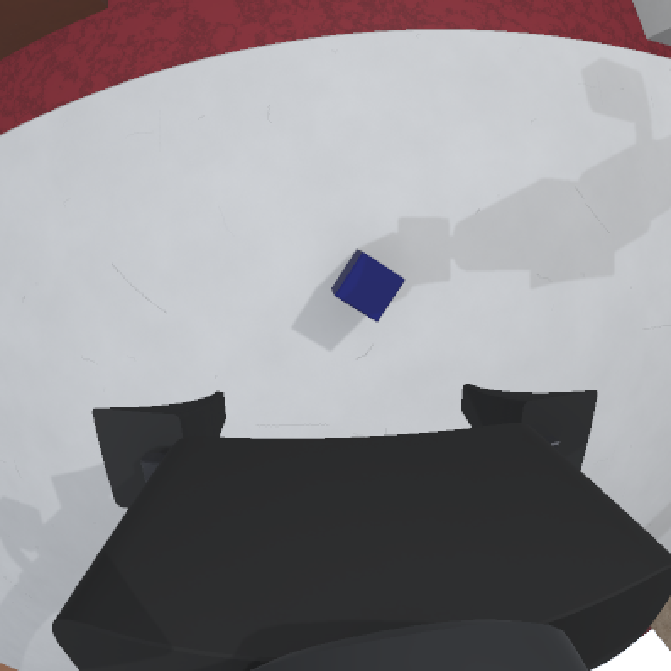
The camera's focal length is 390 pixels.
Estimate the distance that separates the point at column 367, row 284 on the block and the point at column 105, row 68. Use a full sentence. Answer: Measured point to point, the point at column 367, row 284 on the block and the point at column 105, row 68 are 137.9 centimeters apart.
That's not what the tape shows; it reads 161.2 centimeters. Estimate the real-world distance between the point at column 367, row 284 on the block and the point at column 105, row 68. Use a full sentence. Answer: A straight line from the point at column 367, row 284 on the block to the point at column 105, row 68 would be 161.2 centimeters long.
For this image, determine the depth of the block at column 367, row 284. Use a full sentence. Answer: In camera coordinates, the block at column 367, row 284 has a depth of 25.4 centimeters.
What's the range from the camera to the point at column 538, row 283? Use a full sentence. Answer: The point at column 538, row 283 sits 30 centimeters from the camera.
